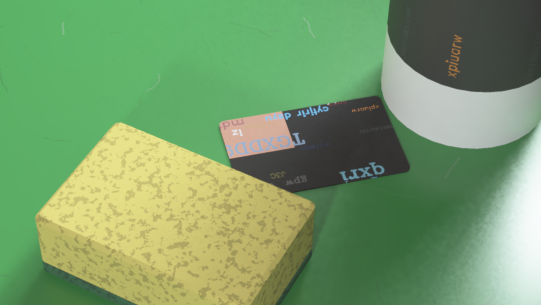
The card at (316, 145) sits 66.8 centimeters from the camera.
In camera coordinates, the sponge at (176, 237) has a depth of 57.9 centimeters.
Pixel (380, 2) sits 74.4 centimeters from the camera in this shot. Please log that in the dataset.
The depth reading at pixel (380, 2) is 74.4 centimeters.
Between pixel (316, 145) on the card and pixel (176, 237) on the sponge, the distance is 11.7 centimeters.
